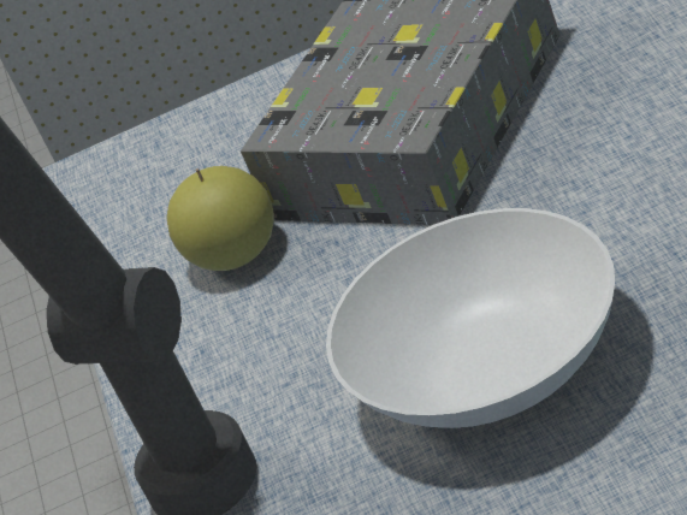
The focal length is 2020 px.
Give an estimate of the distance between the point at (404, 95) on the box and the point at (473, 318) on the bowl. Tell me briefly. Roughly 0.19 metres.
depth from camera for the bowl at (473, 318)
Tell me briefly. It's roughly 1.31 metres from the lens.
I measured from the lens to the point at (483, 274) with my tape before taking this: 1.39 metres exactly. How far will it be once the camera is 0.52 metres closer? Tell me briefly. Going by the figure you gave, it's 0.87 metres.
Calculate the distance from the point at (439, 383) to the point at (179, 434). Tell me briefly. I get 0.18 metres.
